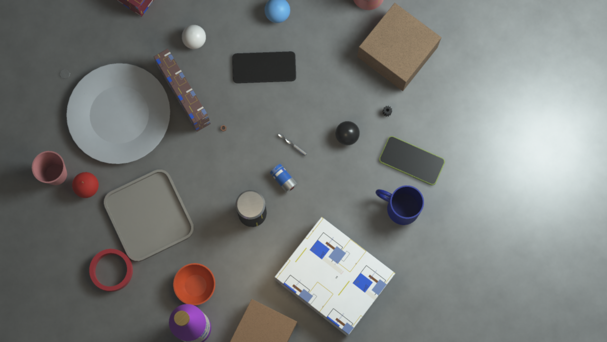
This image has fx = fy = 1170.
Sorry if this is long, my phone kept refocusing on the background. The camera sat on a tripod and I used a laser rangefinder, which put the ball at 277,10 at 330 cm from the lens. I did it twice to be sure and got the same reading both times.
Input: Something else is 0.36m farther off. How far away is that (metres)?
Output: That comes to 3.66m.
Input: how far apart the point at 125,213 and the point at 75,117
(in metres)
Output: It comes to 0.31m.
